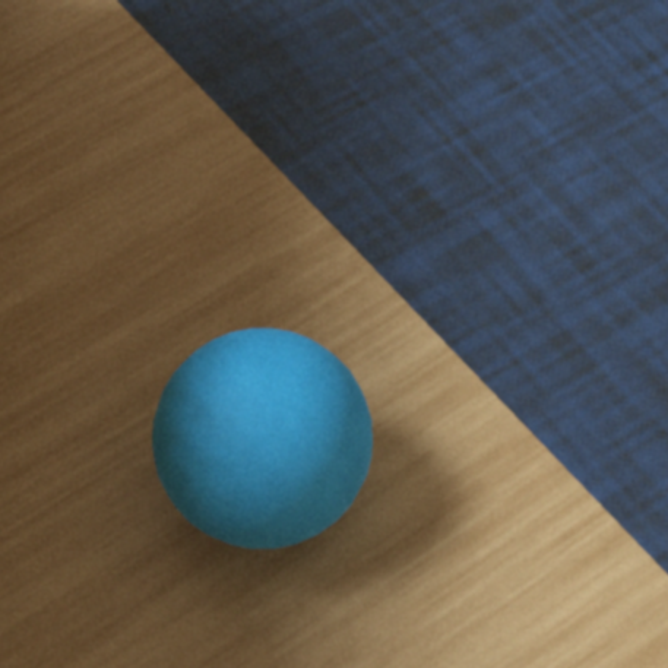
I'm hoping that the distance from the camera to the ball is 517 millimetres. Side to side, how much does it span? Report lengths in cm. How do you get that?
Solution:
Depth ≈ 57.5 cm
Edge pixels: (152, 439), (372, 439)
Size in pixels = 372 - 152 = 220 px
Focal length ≈ 2280 px
Actual size = depth * size in pixels / focal length = 57.5 * 220 / 2280 = 5.5 cm
